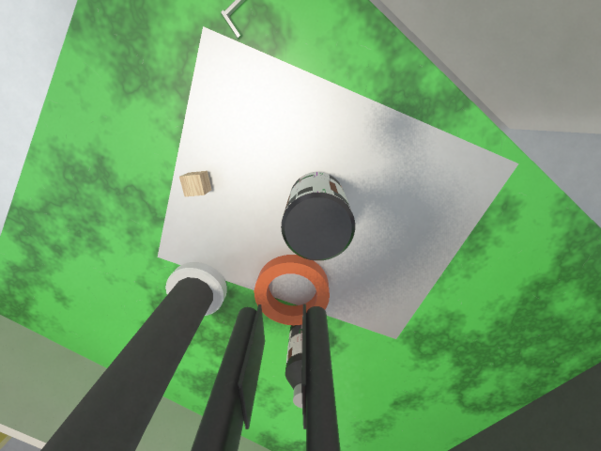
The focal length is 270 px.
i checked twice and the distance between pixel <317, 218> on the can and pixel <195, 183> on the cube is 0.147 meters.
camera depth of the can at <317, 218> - 0.216 meters
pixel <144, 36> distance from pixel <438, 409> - 0.628 meters
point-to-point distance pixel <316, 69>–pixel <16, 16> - 1.177 meters
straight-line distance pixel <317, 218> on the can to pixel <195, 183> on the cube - 0.147 meters
